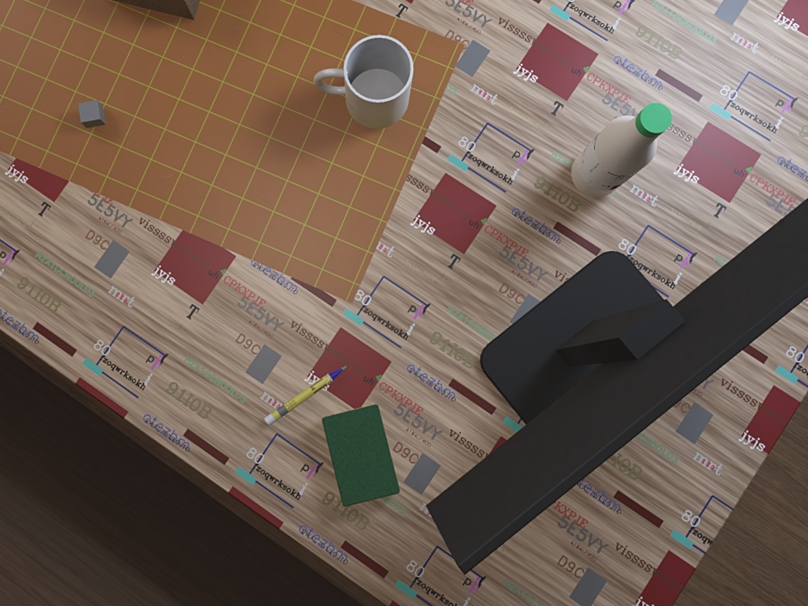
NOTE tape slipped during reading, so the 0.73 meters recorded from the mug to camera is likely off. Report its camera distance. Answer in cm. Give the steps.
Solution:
True size ≈ 9.1 cm
Edge pixels: (347, 55), (407, 106)
Size in pixels = sqrt((407 - 347)^2 + (106 - 55)^2) = 79 px
Focal length ≈ 920 px
Distance = focal length * true size / size in pixels = 920 * 9.1 / 79 = 106.0 cm
